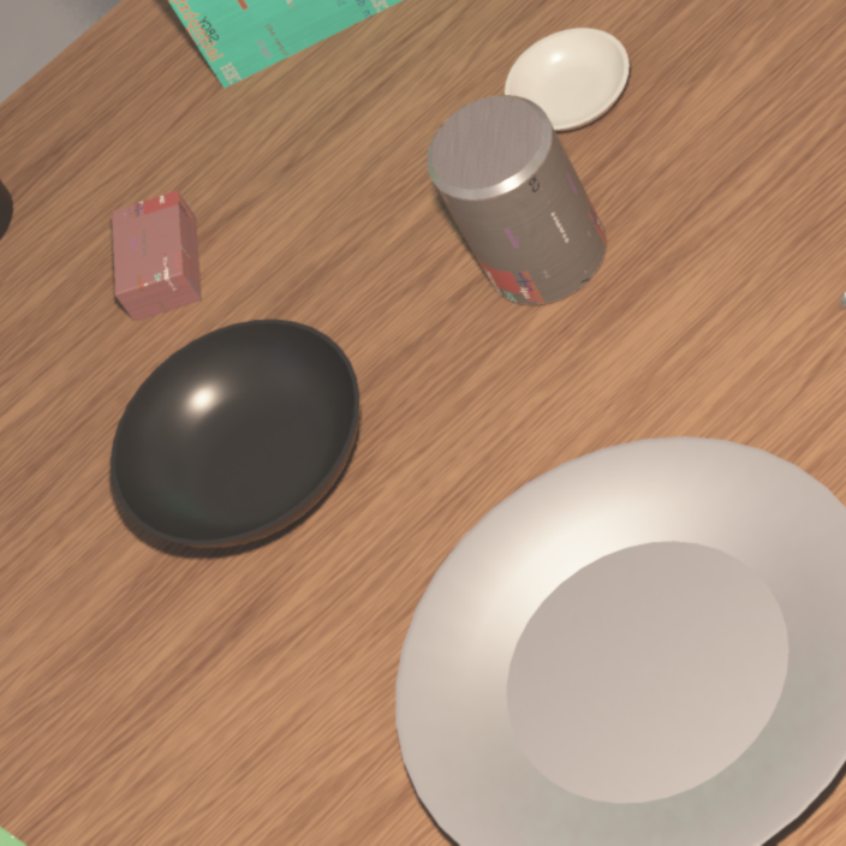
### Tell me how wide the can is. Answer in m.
about 0.07 metres

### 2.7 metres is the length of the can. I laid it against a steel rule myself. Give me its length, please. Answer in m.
About 0.12 metres, going by the photo. Is 2.7 metres a typo?

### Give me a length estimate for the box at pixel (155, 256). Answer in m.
about 0.07 metres

